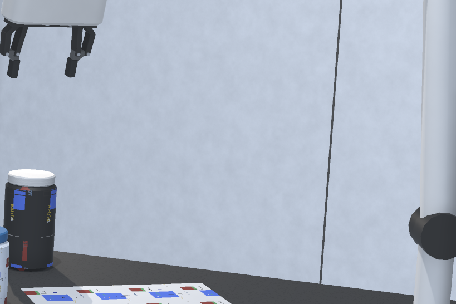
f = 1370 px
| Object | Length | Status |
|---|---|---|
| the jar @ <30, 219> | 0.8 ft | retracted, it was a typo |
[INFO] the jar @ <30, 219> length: 0.5 ft
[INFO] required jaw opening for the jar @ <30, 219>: 0.3 ft
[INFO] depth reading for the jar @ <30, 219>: 7.1 ft
